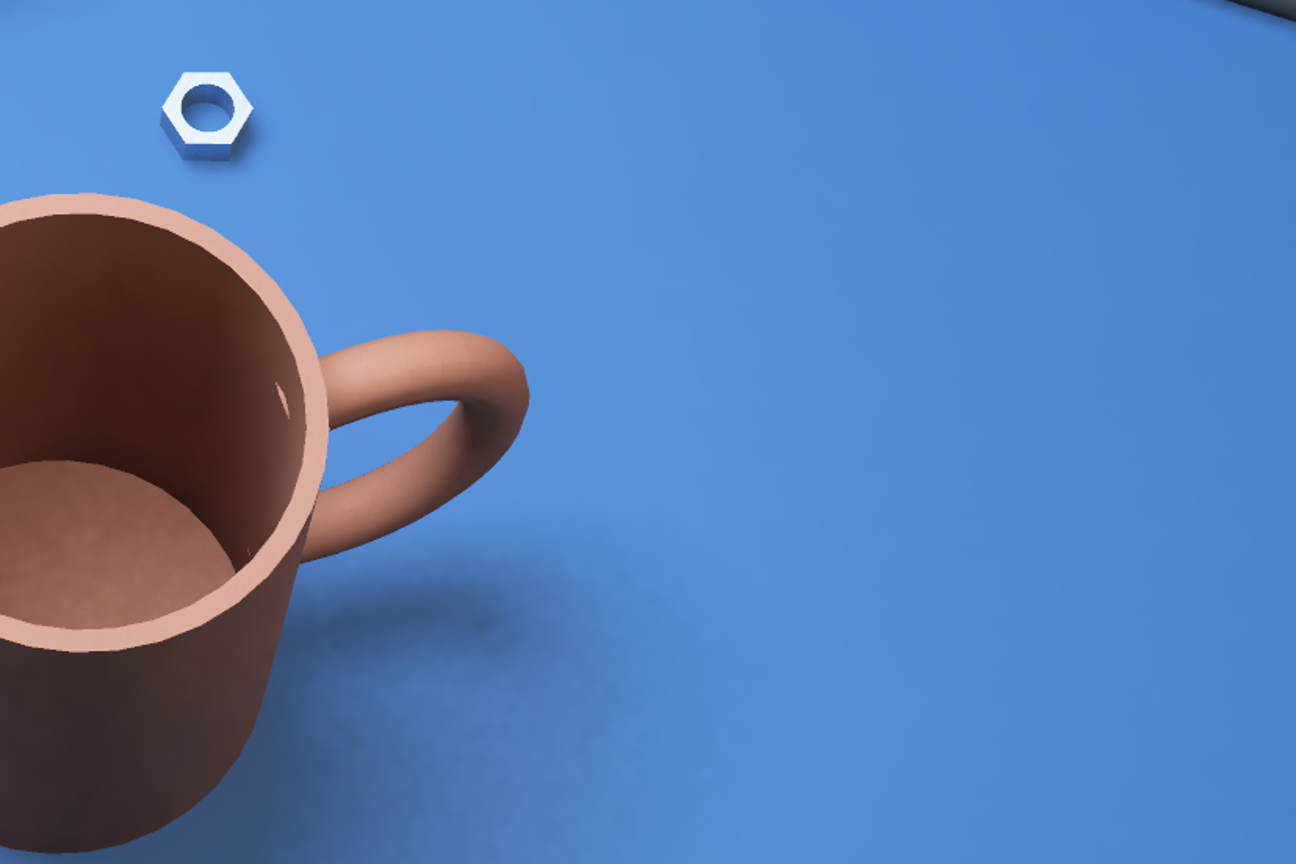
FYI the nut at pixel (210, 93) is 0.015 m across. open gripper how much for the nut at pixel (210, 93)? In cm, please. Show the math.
Actual size ≈ 1.5 cm (your figure)
So the width is 1.5 cm.
